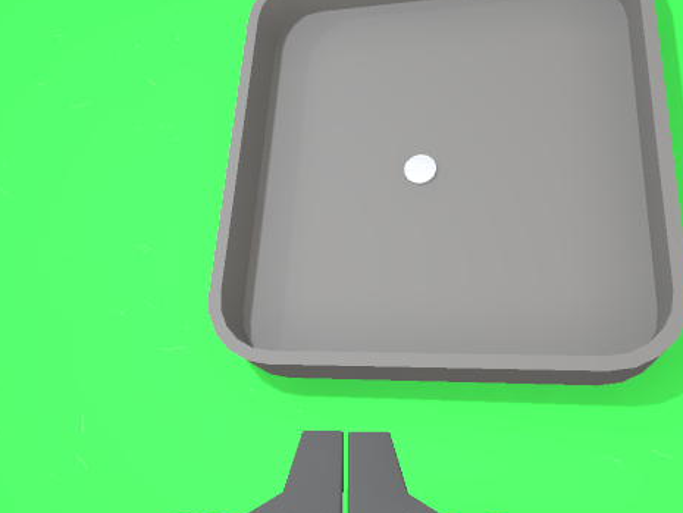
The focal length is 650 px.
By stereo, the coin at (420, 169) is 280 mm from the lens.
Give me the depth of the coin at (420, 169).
280 mm

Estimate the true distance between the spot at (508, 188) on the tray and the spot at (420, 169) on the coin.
38 mm

